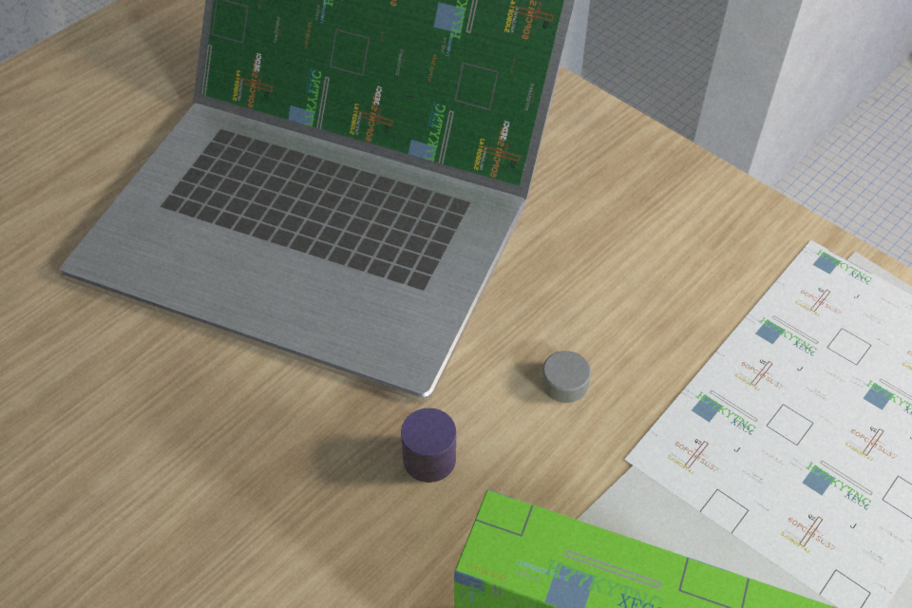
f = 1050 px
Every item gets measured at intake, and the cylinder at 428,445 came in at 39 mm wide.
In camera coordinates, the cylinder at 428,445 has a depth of 767 mm.
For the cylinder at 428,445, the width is 39 mm.
